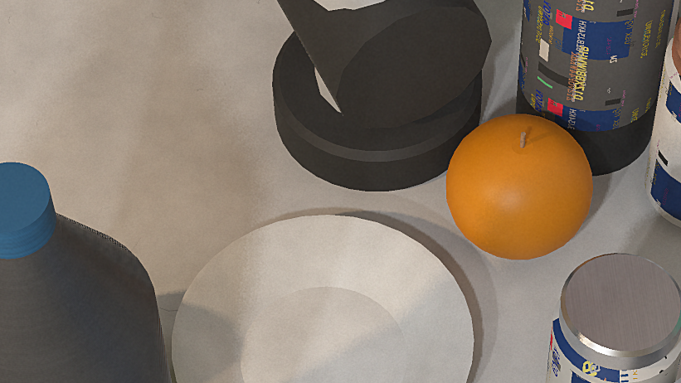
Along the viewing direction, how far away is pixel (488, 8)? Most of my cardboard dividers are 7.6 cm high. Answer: 112.5 cm
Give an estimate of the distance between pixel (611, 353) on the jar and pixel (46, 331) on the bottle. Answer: 27.8 cm
